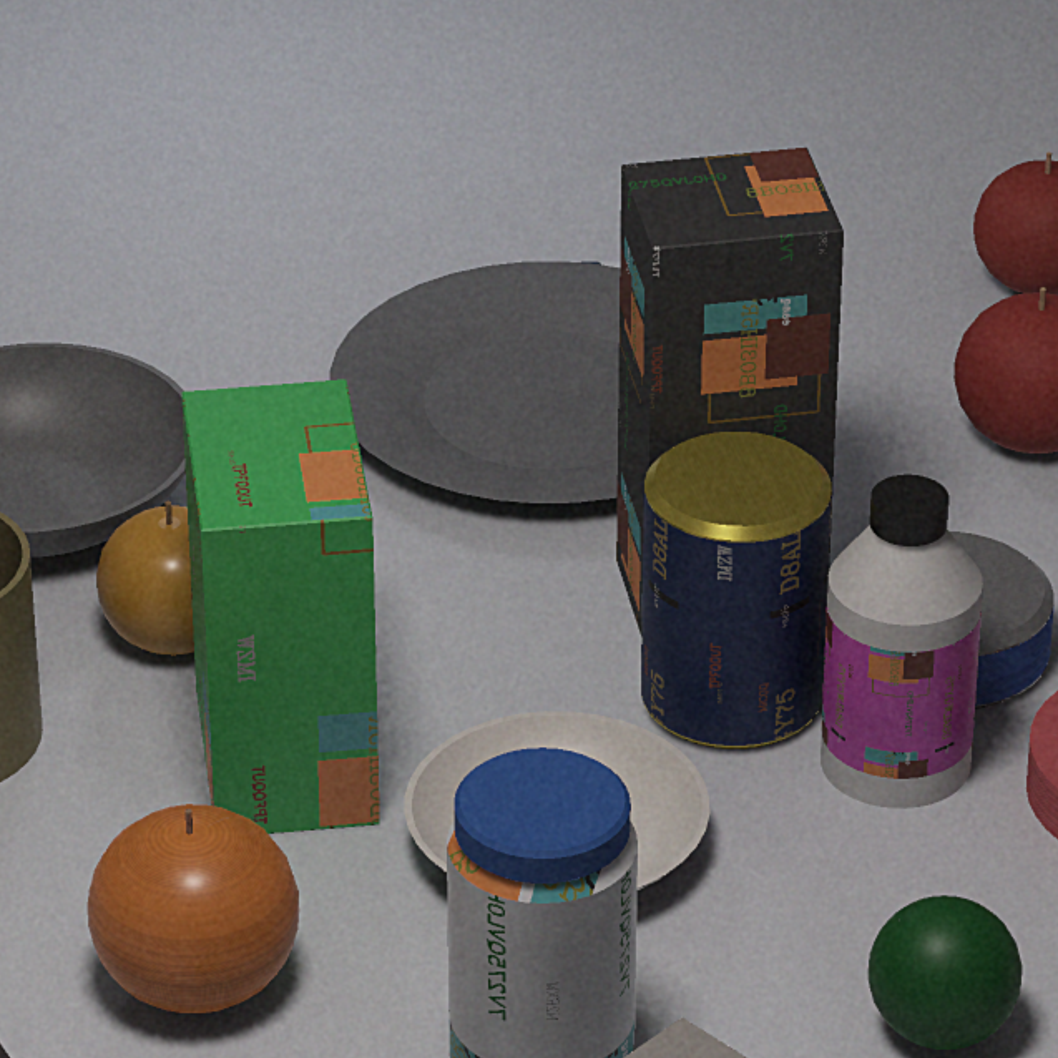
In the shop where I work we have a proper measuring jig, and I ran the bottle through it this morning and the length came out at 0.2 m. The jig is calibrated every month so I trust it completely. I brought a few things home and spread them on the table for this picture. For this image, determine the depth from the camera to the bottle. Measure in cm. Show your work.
True size = 20.0 cm (as stated)
Edge pixels: (893, 808), (911, 476)
Size in the image = √((911 − 893)² + (808 − 476)²) = 332 px
Focal length ≈ 4850 px
Distance from the camera = focal length × true size / size in the image = 4850 × 20.0 / 332 = 292.2 cm
